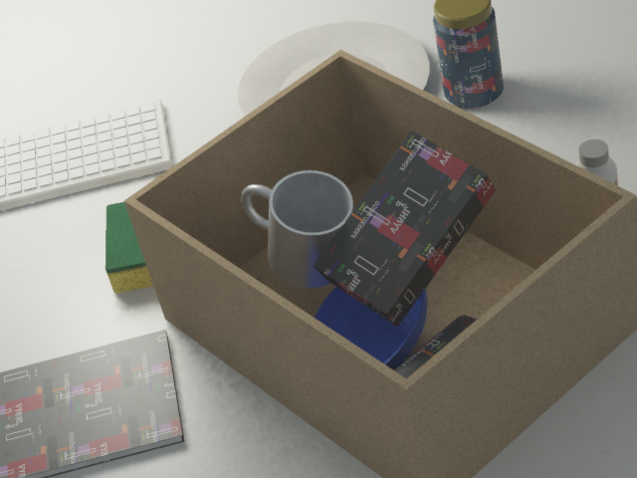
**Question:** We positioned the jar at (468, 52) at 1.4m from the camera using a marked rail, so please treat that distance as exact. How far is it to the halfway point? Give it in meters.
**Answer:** 0.7m

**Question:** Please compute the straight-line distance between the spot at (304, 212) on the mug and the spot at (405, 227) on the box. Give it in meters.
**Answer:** approx. 0.12m

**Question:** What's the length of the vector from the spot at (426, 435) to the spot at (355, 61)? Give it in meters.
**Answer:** approx. 0.38m

